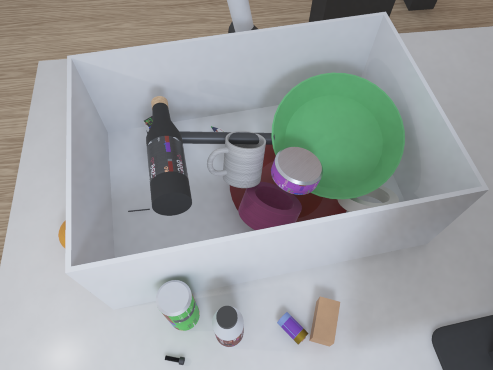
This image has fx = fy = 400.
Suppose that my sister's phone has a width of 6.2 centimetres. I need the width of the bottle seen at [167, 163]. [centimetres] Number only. 5.7
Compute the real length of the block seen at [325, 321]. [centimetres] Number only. 7.3
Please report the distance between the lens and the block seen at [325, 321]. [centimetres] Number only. 65.9
